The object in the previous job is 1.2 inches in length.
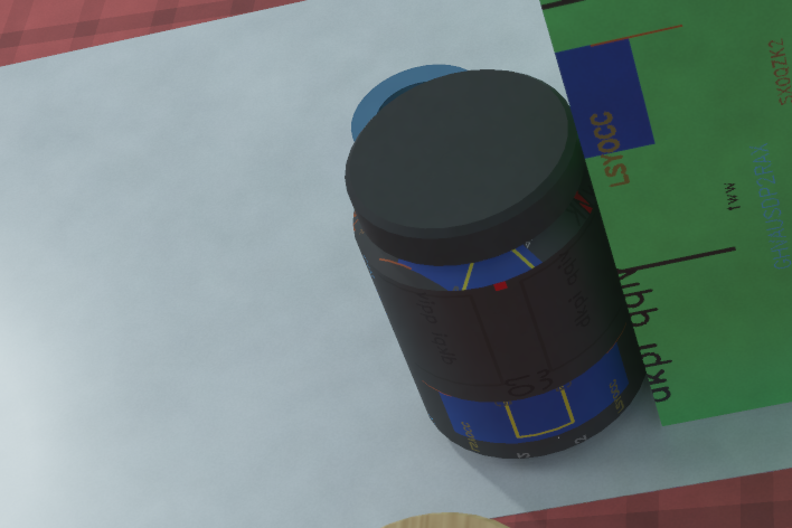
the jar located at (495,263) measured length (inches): 4.6
